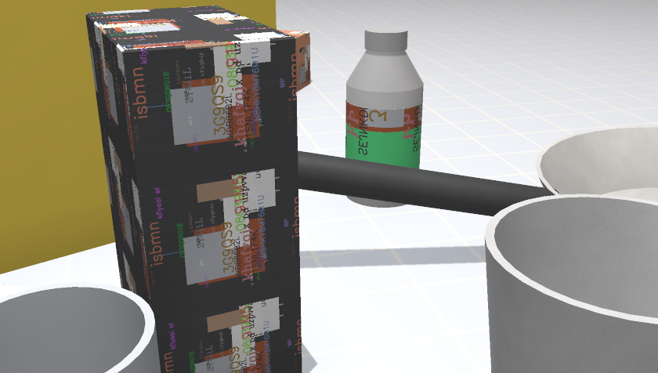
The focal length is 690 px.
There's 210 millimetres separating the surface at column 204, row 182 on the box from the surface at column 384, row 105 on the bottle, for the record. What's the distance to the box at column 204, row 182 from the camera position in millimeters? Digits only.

237

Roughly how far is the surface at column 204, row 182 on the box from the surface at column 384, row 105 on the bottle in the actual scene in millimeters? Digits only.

210

